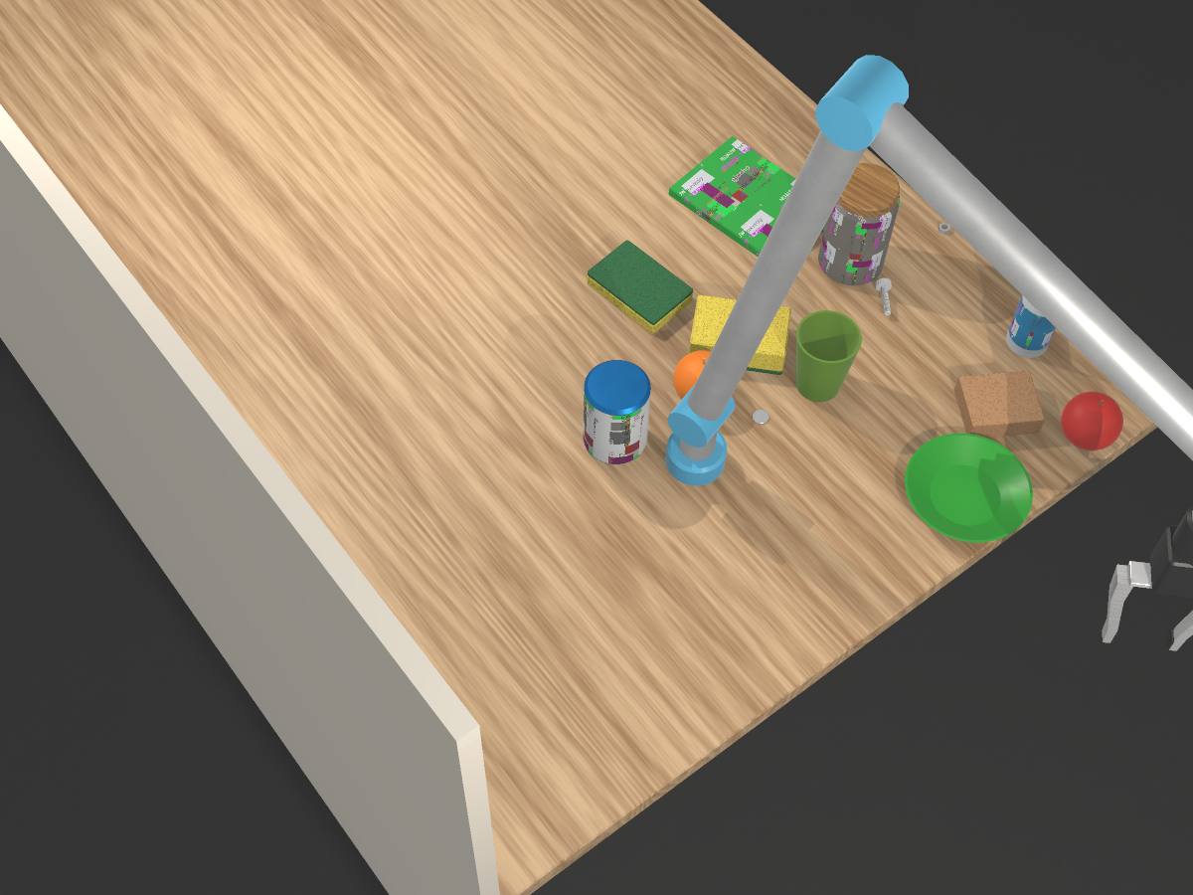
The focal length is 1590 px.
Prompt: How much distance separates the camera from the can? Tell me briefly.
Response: Around 1.73 meters.

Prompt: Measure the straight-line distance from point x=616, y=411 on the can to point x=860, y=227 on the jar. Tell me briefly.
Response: 0.39 meters or so.

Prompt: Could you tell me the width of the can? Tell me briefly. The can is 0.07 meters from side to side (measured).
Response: 0.07 meters wide.

